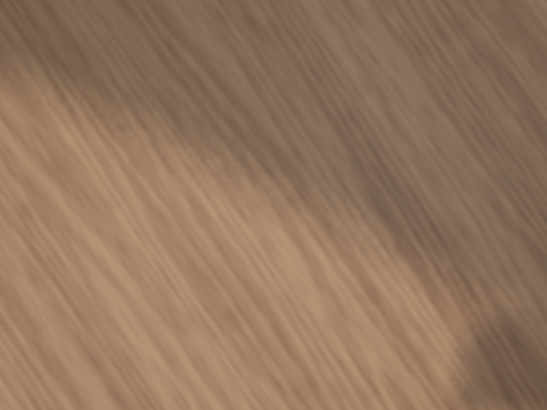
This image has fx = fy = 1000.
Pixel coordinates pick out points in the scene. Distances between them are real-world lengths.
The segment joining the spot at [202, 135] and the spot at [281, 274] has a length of 7 cm.
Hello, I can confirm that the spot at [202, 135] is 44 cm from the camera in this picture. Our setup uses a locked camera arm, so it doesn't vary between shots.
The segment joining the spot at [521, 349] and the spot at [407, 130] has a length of 10.8 cm.
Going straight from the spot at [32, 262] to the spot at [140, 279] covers 4.6 cm.
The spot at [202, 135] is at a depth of 44 cm.
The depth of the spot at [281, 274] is 43 cm.
